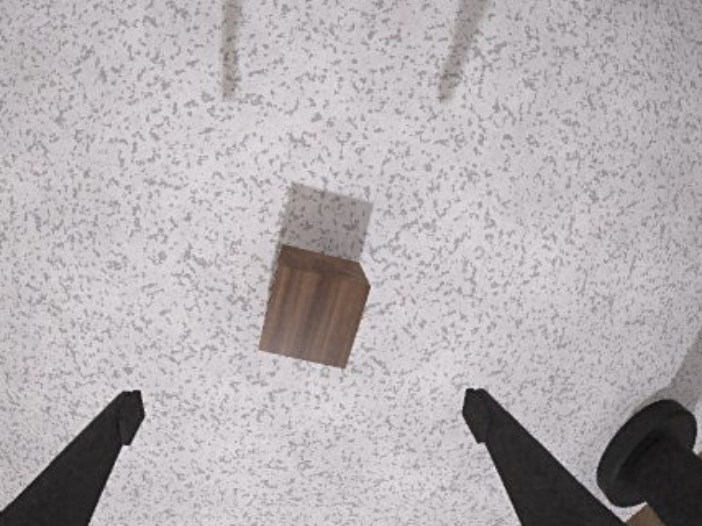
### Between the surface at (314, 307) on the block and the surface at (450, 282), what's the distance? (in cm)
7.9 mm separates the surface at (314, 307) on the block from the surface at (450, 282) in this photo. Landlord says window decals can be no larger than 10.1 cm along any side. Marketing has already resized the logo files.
About 7.9 cm, going by the photo. Is 7.9 mm a typo?

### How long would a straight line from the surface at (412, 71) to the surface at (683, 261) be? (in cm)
21.2 cm

